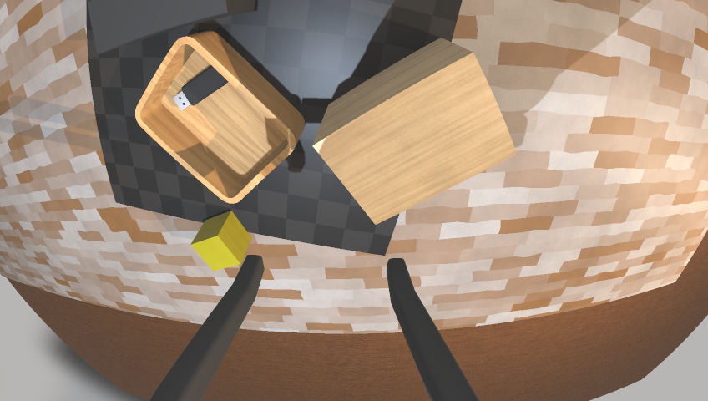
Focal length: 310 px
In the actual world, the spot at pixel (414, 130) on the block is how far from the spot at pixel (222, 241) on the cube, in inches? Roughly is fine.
7

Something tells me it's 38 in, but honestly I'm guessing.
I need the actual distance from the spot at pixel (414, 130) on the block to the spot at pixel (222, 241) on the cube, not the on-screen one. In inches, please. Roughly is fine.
7

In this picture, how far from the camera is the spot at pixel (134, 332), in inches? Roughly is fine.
80

